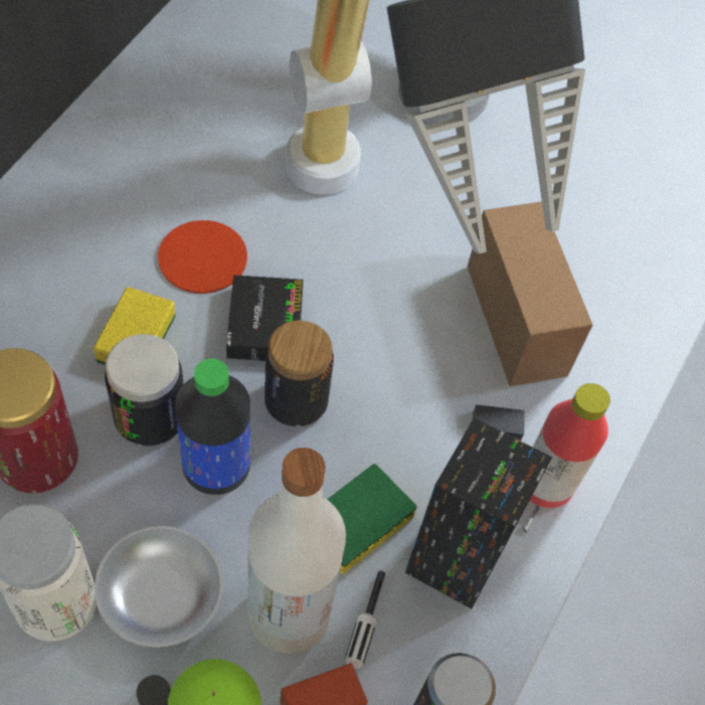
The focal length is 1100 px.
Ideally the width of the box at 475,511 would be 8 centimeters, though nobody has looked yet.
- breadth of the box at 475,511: 7 centimeters
